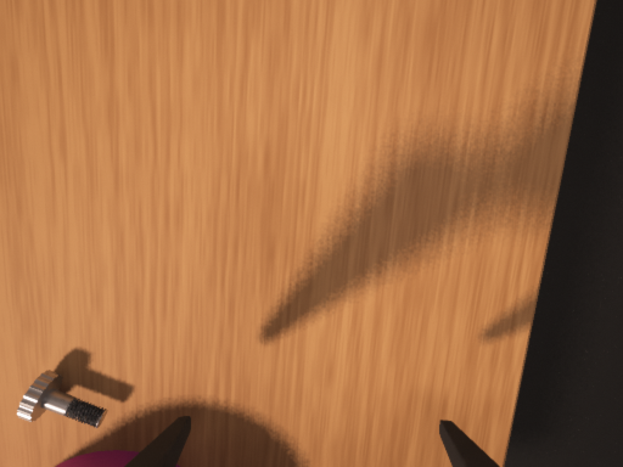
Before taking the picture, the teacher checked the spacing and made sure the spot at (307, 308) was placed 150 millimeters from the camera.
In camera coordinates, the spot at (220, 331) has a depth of 152 millimeters.
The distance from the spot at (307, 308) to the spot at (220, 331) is 34 millimeters.
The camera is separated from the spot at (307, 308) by 150 millimeters.
